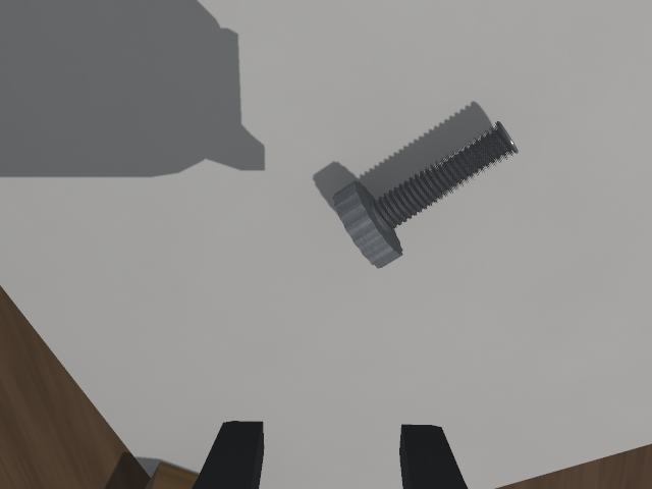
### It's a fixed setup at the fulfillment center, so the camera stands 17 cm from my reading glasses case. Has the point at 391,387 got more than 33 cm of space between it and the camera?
Nope

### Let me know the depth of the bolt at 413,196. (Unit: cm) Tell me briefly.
Maybe 16.1 cm.

